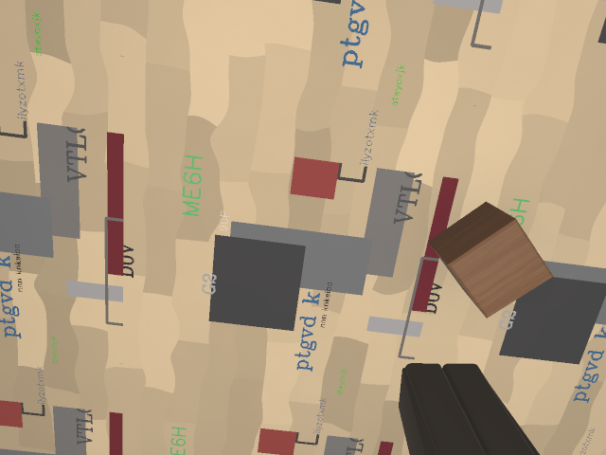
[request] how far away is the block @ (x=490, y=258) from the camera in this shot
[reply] About 20.7 centimetres
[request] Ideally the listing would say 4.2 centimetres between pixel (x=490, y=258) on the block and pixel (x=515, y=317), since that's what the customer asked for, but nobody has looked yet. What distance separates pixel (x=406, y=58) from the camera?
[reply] About 21.3 centimetres
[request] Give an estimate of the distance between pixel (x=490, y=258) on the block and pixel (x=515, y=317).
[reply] About 7.5 centimetres
